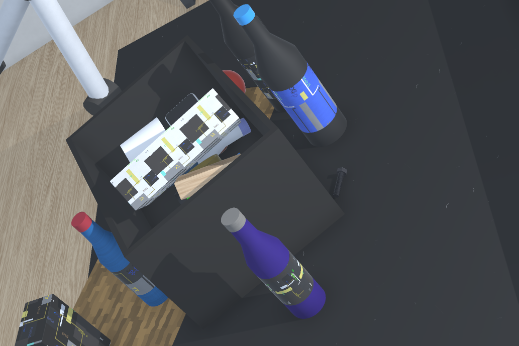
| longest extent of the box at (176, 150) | 0.21 m. |
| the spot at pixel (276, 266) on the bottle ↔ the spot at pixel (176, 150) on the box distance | 0.24 m. |
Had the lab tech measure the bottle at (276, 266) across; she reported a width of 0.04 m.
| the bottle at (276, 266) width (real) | 0.04 m. |
